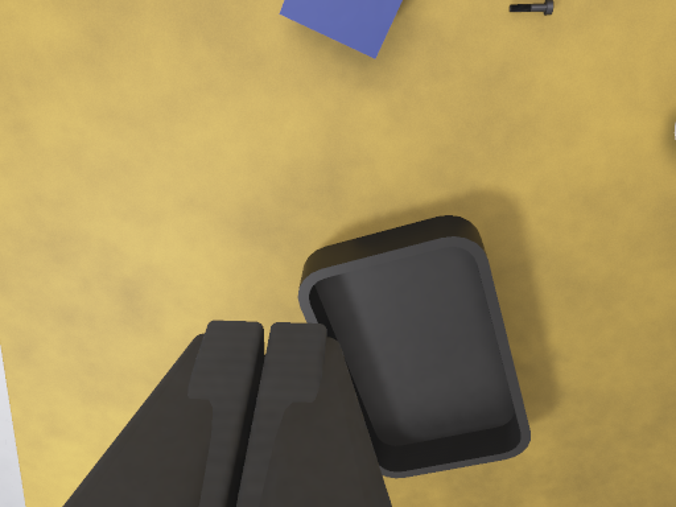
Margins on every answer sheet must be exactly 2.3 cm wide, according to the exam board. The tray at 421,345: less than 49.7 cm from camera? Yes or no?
Yes
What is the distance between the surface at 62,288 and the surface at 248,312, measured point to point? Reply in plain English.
Measured in 3D, the distance from the surface at 62,288 to the surface at 248,312 is 12.7 cm.
